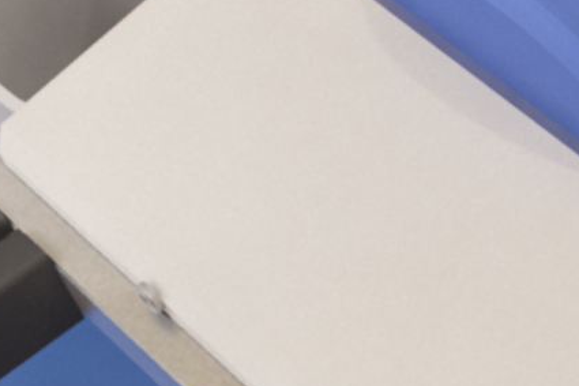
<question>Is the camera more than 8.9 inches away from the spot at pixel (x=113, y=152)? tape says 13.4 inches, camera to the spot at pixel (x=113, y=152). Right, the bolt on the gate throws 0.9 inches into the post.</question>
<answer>Yes</answer>
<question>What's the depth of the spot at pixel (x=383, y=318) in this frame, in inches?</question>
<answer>12.5 inches</answer>
